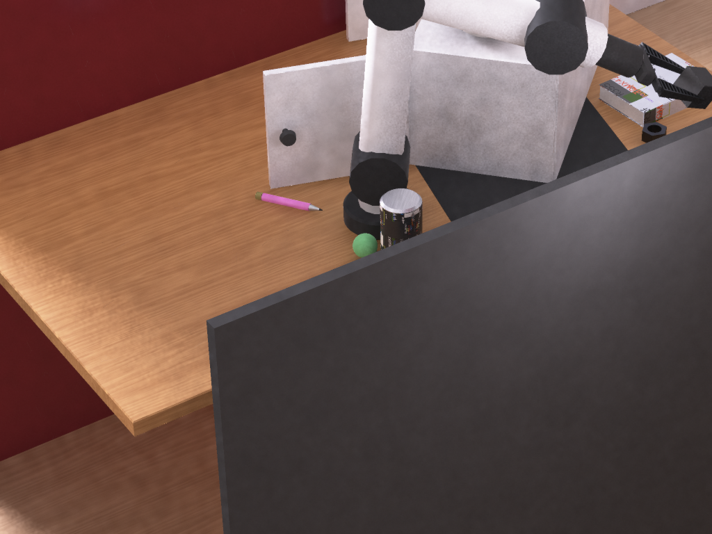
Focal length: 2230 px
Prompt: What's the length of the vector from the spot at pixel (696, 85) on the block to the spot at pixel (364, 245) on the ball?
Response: 0.57 m

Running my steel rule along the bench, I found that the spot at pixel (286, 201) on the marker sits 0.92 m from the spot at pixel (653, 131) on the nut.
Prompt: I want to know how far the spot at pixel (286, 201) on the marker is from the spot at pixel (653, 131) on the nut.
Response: 0.92 m

